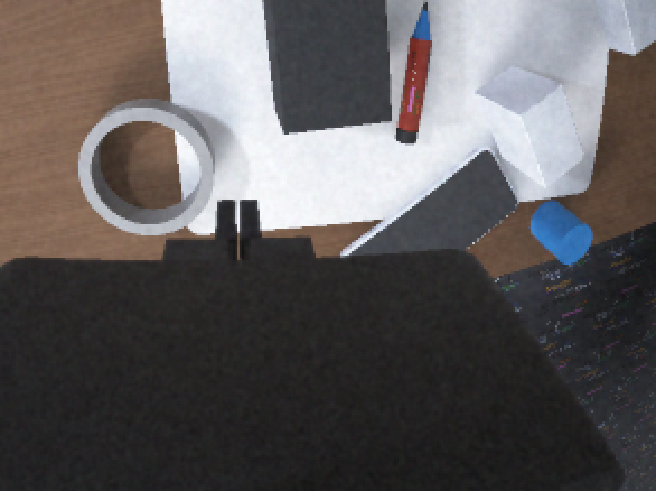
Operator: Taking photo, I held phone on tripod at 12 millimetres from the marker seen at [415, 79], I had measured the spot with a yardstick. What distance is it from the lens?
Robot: About 315 millimetres, going by the photo. Is 12 millimetres a typo?
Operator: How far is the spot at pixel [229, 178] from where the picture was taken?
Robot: 341 millimetres or so.
